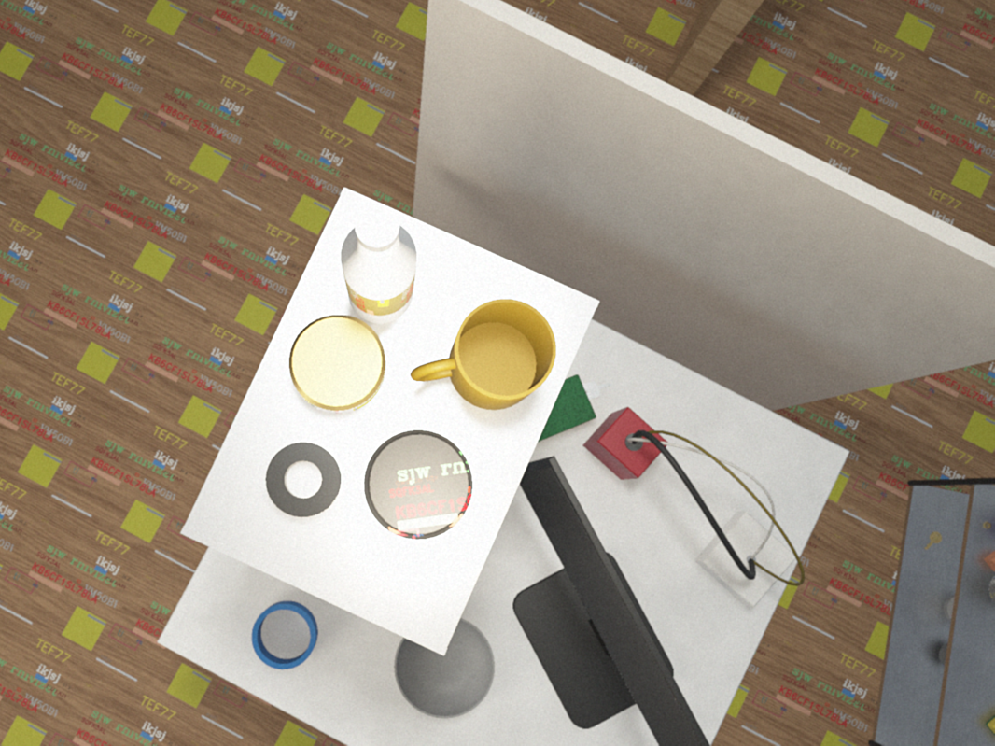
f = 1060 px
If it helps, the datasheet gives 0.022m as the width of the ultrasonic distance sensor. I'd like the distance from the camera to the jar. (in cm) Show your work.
Physical span ~ 8.6 cm
Opposite edges: (363, 484), (472, 484)
Span in the image = 472 - 363 = 109 px
Distance = focal length * physical span / span in the image = 1060 * 8.6 / 109 = 83.6 cm
